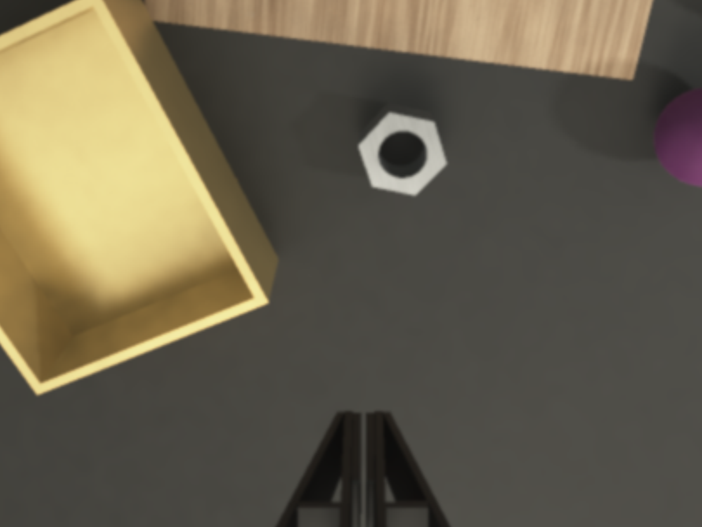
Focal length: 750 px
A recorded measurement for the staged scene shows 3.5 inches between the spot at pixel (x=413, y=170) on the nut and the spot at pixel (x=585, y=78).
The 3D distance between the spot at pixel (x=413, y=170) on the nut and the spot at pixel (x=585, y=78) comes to 3.5 inches.
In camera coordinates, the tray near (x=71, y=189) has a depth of 14 inches.
